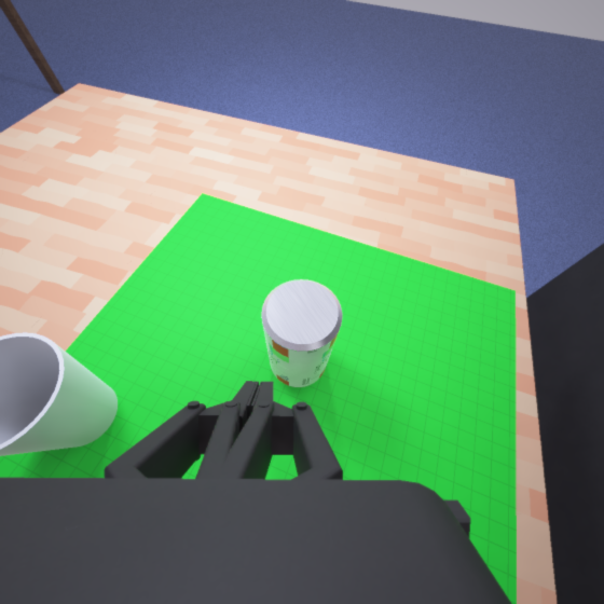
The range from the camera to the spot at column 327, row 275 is 15.6 in.
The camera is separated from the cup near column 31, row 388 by 10.4 in.
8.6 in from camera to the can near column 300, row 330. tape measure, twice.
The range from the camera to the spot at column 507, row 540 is 10.1 in.
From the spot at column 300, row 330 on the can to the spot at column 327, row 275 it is 7.5 in.
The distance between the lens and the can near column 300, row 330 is 8.6 in.
